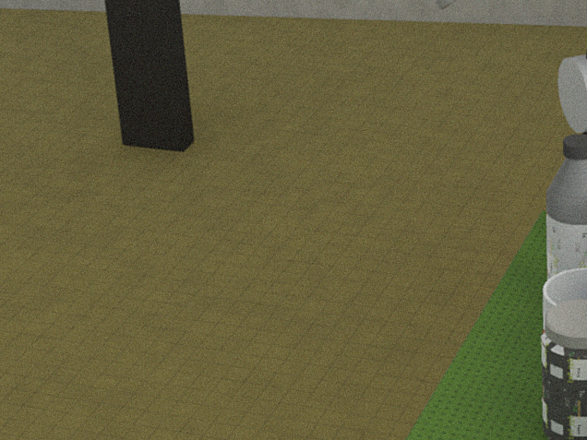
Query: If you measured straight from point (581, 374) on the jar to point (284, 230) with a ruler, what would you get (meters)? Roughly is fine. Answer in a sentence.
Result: My estimate is 2.3 m.
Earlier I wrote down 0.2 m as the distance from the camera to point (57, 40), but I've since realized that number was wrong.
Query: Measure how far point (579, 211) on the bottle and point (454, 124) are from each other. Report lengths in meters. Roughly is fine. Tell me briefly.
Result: Roughly 2.5 m in a straight line.
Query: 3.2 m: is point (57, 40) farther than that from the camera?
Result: Yes.
